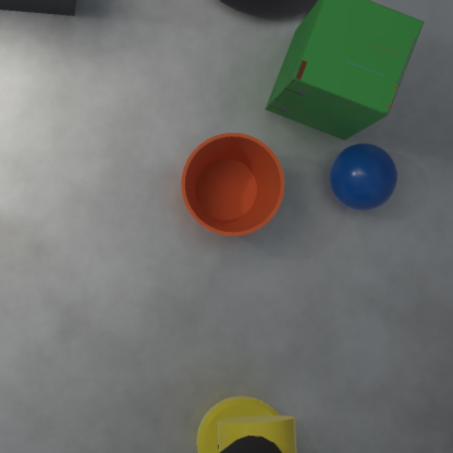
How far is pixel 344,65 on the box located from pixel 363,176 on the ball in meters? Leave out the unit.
0.179

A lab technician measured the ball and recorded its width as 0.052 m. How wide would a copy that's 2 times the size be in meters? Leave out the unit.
0.104

